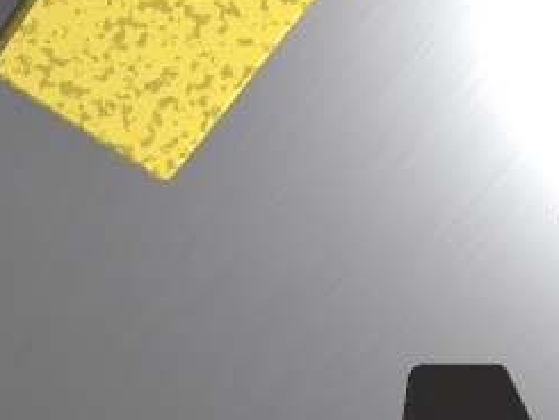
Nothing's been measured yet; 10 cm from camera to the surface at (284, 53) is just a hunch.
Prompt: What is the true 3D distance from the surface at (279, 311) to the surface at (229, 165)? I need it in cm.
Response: 6.3

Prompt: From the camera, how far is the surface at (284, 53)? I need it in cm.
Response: 37.8

